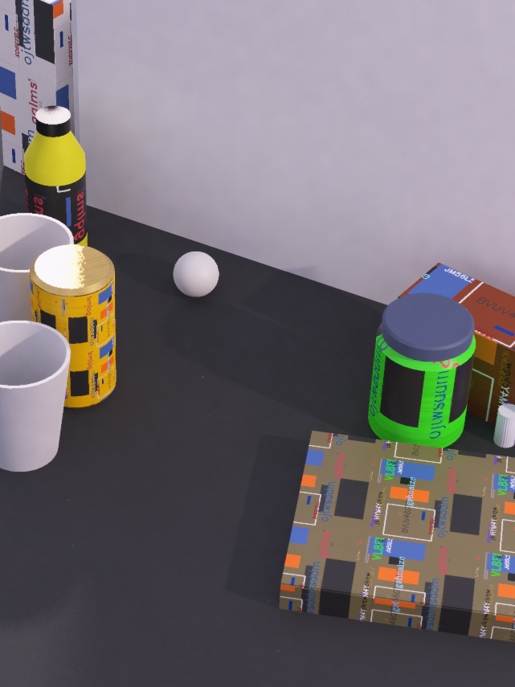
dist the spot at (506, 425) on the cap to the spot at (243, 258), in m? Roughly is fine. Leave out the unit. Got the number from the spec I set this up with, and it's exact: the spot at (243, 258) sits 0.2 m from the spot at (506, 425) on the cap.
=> 0.2
